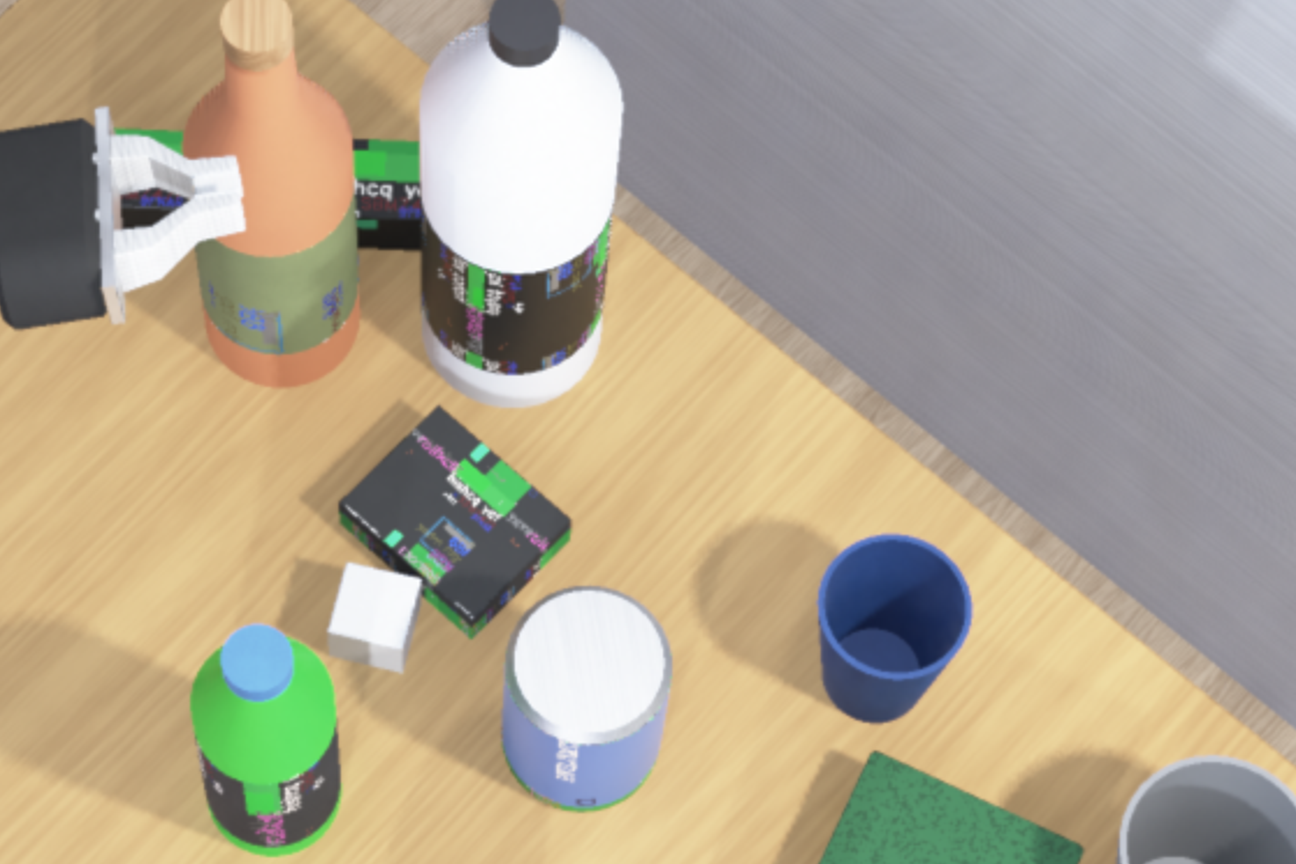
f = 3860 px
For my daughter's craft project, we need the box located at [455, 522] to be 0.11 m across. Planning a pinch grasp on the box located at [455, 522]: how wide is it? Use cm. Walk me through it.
Distance from the camera ≈ 181.3 cm
Edge pixels: (385, 459), (524, 582)
Apparent size = √((524 - 385)² + (582 - 459)²) = 186 px
True size = distance from the camera × apparent size / focal length = 181.3 × 186 / 3860 = 8.7 cm
